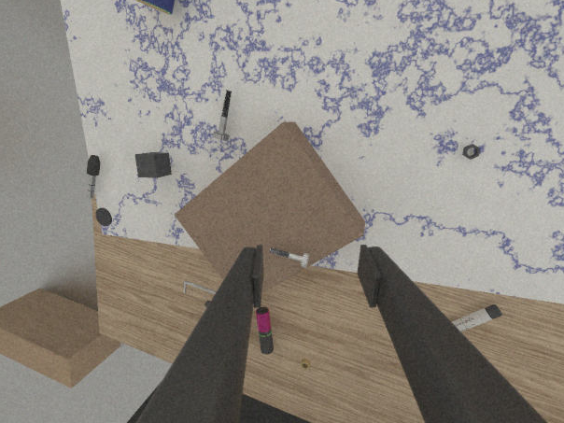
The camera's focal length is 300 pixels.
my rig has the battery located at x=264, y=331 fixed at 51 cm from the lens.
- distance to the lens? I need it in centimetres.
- 51 cm
